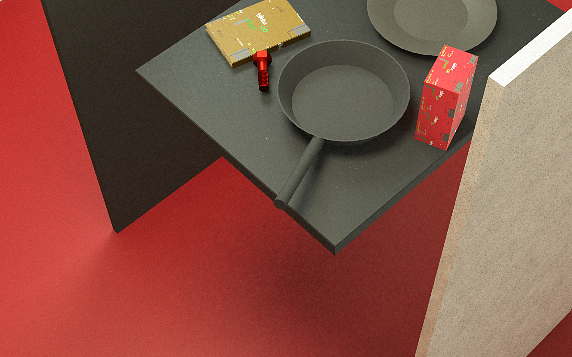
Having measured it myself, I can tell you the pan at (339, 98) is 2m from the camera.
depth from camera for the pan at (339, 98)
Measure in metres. 2m.
